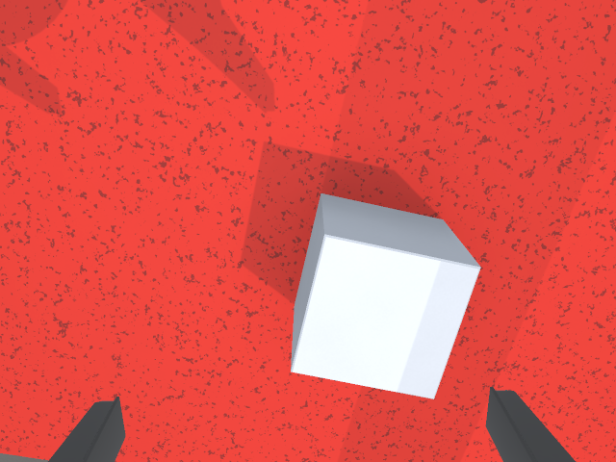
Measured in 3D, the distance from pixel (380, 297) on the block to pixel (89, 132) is 133 mm.
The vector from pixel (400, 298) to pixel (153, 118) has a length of 120 mm.
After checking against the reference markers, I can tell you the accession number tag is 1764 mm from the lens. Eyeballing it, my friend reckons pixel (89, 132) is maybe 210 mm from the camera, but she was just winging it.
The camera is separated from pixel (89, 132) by 212 mm.
